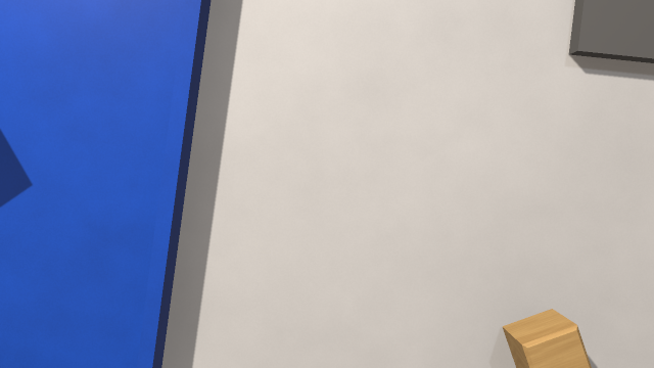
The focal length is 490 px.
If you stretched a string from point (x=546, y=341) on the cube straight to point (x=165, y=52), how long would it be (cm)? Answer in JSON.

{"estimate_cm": 21.7}

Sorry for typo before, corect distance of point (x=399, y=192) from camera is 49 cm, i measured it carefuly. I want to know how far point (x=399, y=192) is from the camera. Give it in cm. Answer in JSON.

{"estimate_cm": 49}

